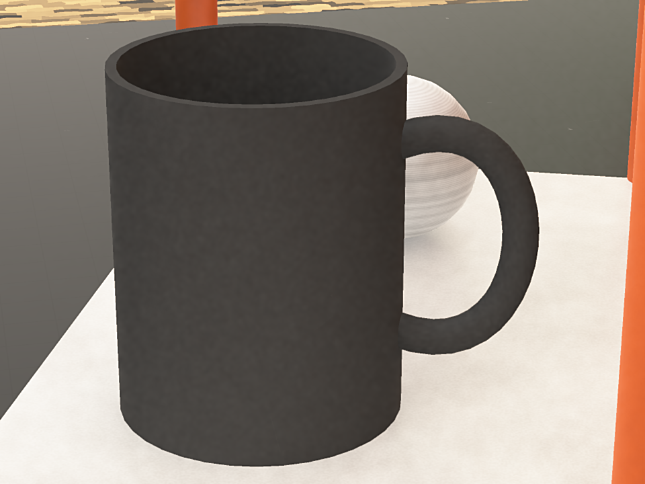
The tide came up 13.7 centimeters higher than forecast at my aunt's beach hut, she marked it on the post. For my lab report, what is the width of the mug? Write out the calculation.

Depth: about 47.8 cm
Edges: (113, 251), (539, 231)
Size in pixels = sqrt((539 - 113)^2 + (251 - 231)^2) = 426 px
Focal length: about 1790 px
Real size = depth * size in pixels / focal length = 47.8 * 426 / 1790 = 11.4 cm
